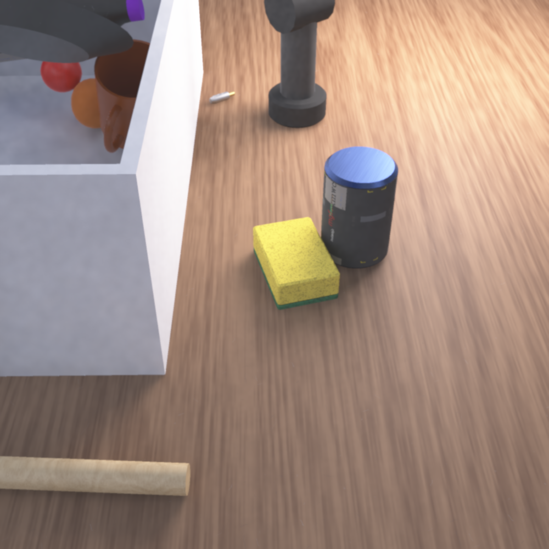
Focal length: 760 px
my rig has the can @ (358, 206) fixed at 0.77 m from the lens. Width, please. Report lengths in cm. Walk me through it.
Distance from the camera = 77.0 cm (from the question)
Opposite edges: (322, 203), (393, 211)
Apparent size = √((393 - 322)² + (211 - 203)²) = 71 px
True size = distance from the camera × apparent size / focal length = 77.0 × 71 / 760 = 7.2 cm
